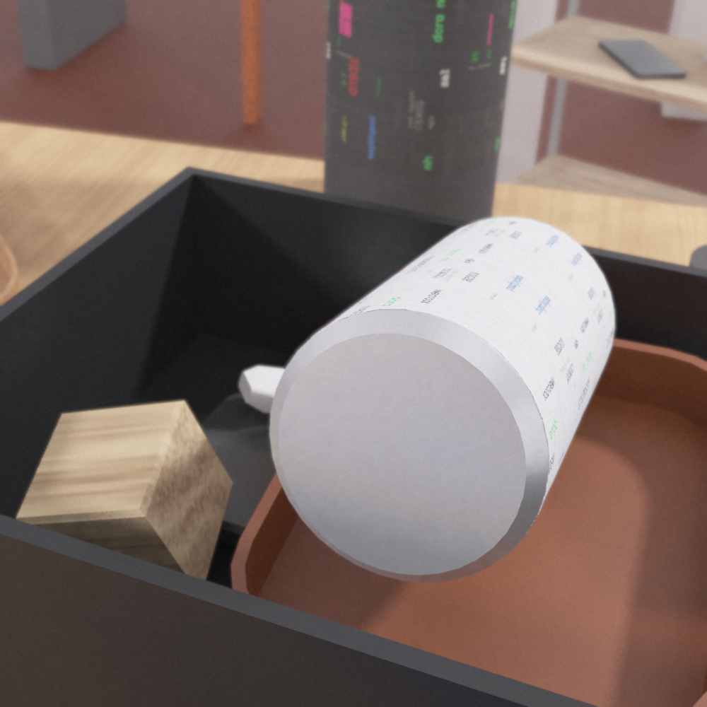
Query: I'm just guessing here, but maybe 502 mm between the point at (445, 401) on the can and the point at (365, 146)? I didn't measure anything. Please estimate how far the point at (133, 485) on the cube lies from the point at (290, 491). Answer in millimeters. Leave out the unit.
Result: 56
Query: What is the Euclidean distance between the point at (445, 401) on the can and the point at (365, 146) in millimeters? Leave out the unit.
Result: 293
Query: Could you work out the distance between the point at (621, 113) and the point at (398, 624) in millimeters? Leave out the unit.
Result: 3108
